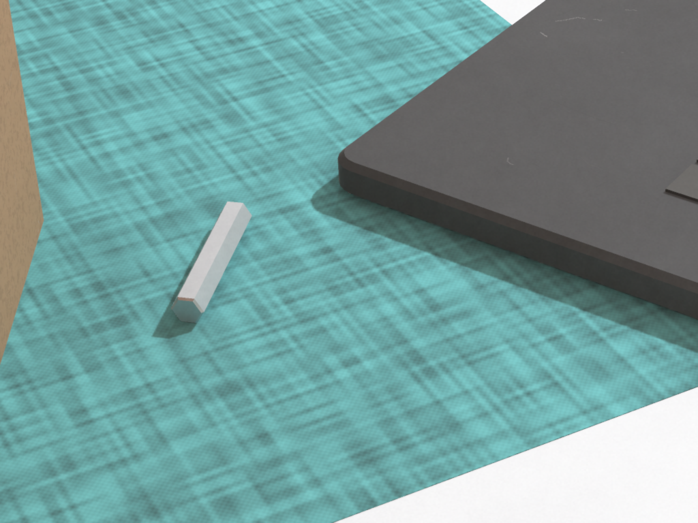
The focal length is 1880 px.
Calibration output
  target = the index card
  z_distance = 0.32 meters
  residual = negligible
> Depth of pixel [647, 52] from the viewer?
The depth is 0.608 meters.
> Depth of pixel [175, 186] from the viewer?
The depth is 0.575 meters.
